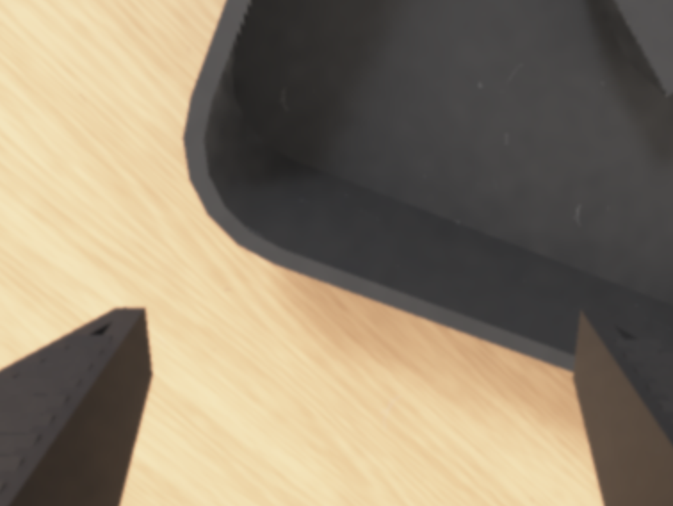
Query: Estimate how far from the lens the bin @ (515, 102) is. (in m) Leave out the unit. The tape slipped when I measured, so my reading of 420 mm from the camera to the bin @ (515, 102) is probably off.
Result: 0.31
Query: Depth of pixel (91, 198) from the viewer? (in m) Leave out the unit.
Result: 0.33
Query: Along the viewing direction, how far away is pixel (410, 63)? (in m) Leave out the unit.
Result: 0.303
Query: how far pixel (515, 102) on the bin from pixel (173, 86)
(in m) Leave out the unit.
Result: 0.119
